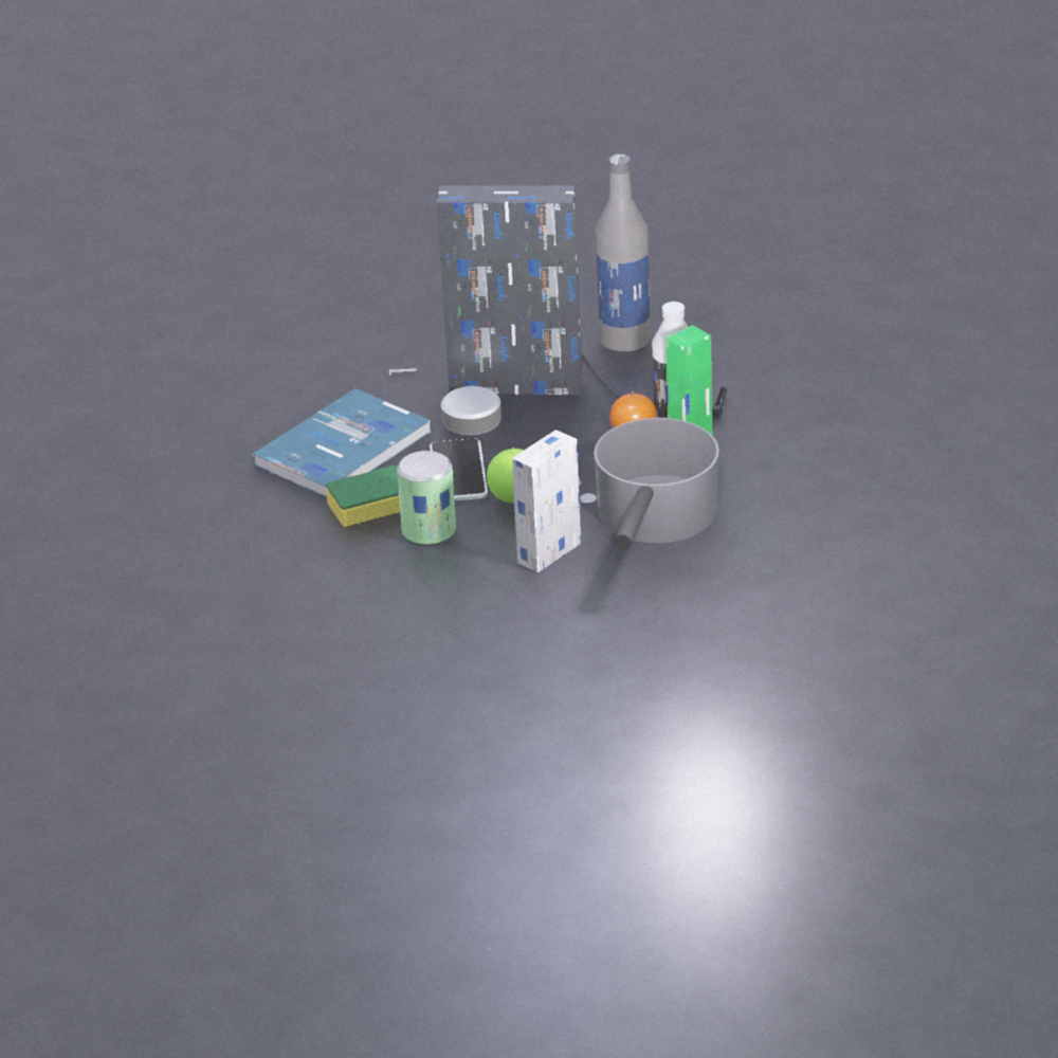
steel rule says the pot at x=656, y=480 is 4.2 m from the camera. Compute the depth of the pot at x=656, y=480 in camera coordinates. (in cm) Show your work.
Distance from the camera = 420.0 cm (given)
Answer: 420.0 cm
